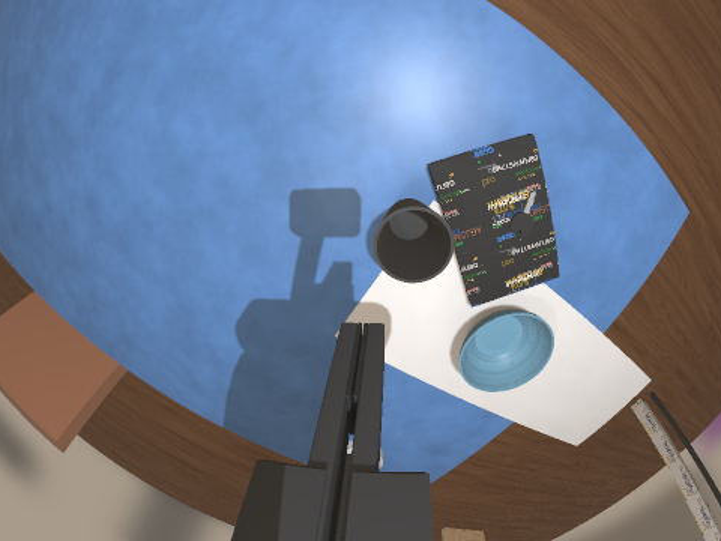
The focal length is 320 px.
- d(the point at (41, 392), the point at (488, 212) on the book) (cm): 202
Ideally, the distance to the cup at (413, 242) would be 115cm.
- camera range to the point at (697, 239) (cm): 109
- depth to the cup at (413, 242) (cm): 33
